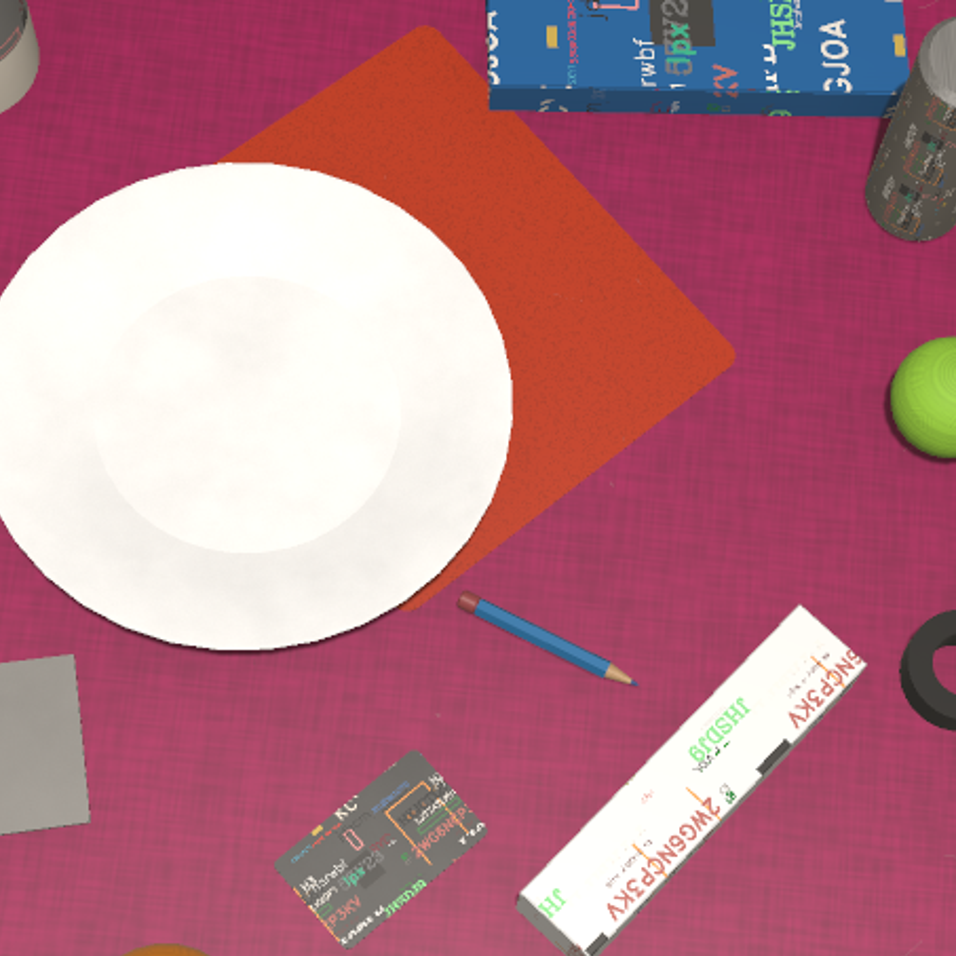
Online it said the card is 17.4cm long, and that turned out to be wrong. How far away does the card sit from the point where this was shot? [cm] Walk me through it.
Physical span ~ 8.4 cm
Edges: (310, 907), (451, 788)
Span in the image = sqrt((451 - 310)**2 + (907 - 788)**2) = 185 px
Focal length ~ 2190 px
Depth = focal length * physical span / span in the image = 2190 * 8.4 / 185 = 99.4 cm
